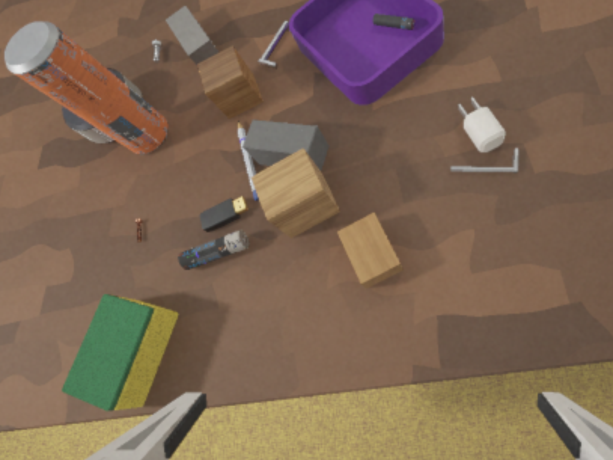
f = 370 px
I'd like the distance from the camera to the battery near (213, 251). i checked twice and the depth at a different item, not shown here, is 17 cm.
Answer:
36.7 cm.
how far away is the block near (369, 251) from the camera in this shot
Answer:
30.3 cm.
